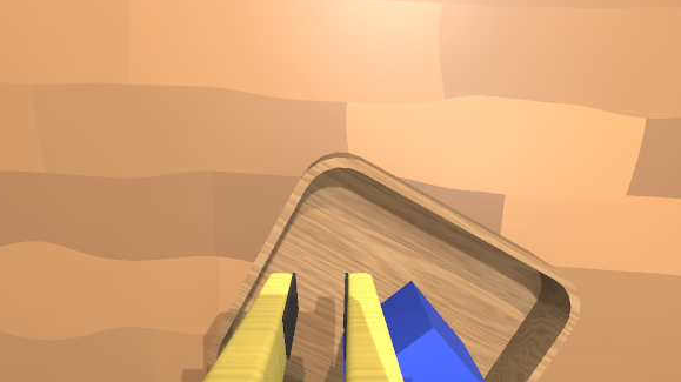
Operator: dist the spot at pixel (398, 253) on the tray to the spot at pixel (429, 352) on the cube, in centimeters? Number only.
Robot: 5.3
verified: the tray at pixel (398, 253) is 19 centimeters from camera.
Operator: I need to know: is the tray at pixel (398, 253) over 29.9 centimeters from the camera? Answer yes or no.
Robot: No
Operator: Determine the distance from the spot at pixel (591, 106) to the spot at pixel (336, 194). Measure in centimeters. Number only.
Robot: 13
